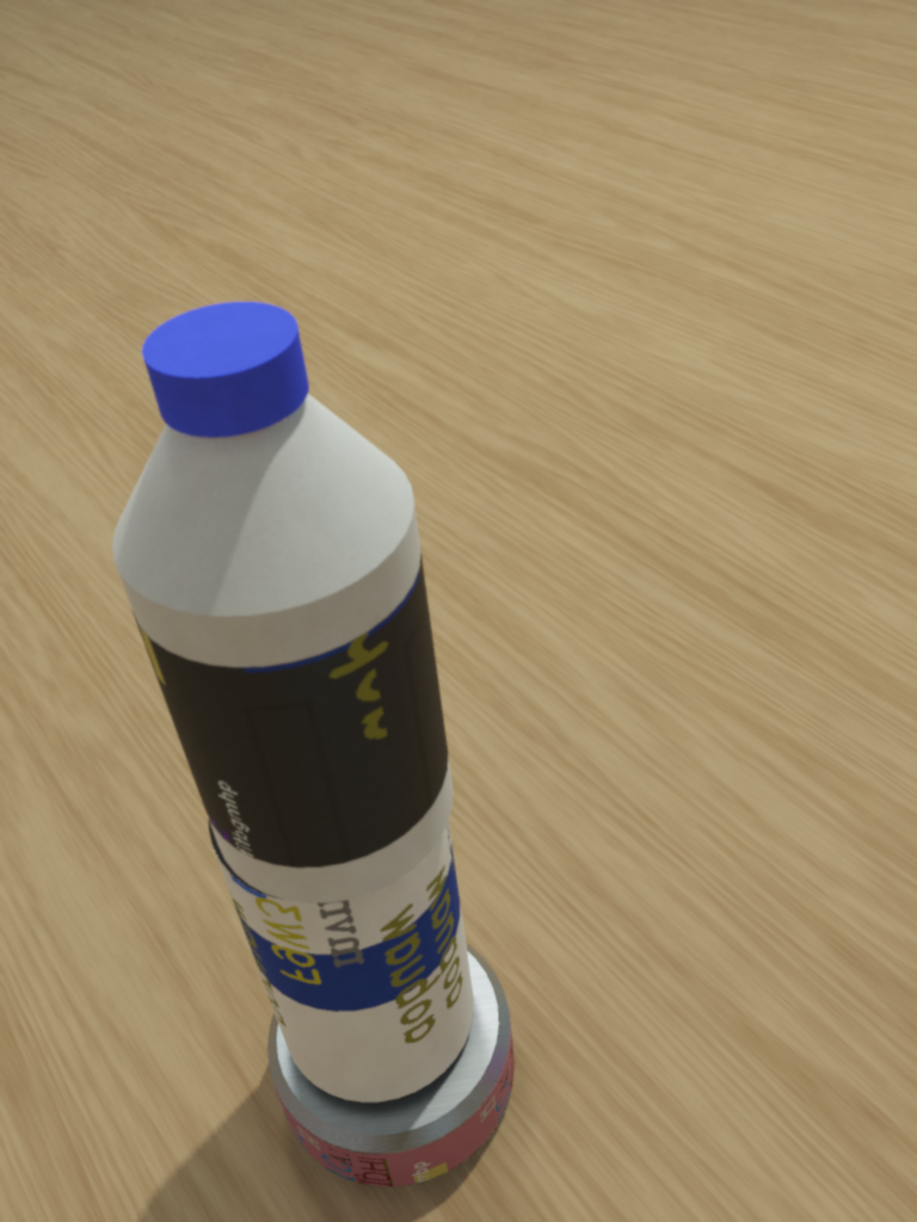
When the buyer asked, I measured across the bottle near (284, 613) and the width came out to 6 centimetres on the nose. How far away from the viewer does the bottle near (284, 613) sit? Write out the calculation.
Physical size = 6.0 cm, as given
Edge pixels: (146, 649), (420, 552)
Size in pixels = sqrt((420 - 146)^2 + (649 - 552)^2) = 291 px
Focal length ≈ 1130 px
Depth = focal length * physical size / size in pixels = 1130 * 6.0 / 291 = 23.3 cm
